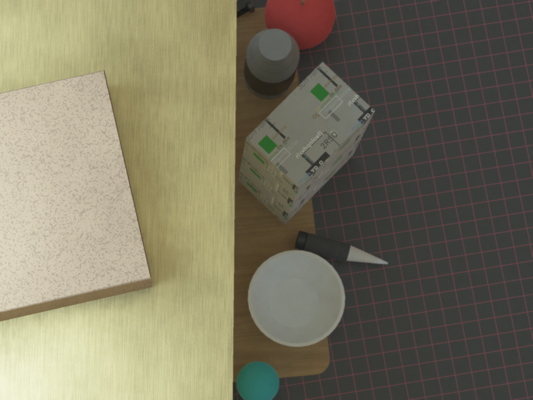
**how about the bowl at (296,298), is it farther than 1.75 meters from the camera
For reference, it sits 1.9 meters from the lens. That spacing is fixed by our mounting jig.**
yes

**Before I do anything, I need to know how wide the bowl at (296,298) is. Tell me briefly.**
0.11 meters

